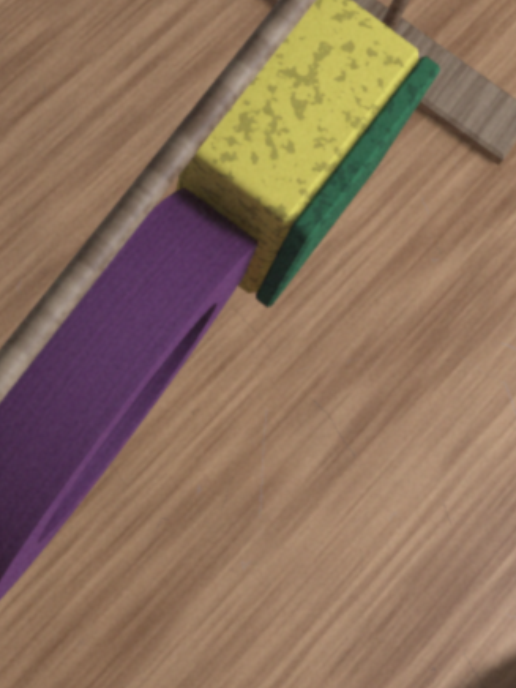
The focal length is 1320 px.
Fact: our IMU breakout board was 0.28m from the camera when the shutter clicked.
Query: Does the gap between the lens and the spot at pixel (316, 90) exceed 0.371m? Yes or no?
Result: no
